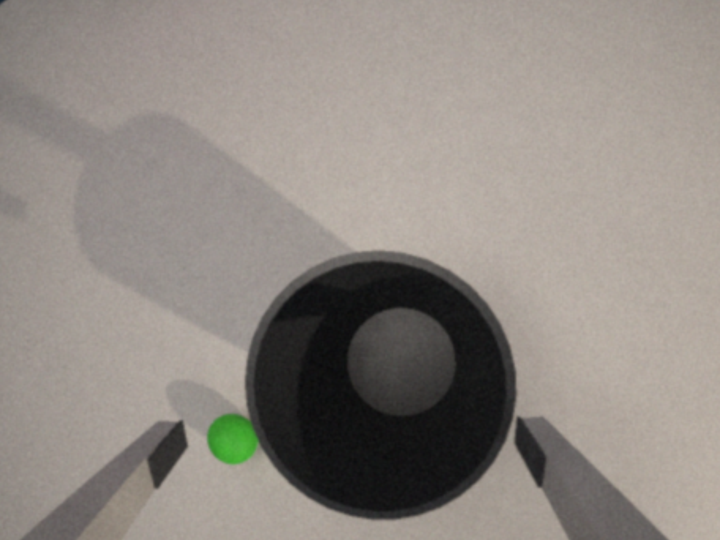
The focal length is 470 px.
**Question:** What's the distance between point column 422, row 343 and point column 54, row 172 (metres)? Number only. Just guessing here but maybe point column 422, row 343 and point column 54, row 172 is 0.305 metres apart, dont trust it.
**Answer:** 0.266

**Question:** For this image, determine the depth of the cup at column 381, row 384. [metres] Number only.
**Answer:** 0.218

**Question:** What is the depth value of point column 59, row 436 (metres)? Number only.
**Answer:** 0.253

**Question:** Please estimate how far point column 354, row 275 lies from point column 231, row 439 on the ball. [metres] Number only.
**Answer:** 0.113

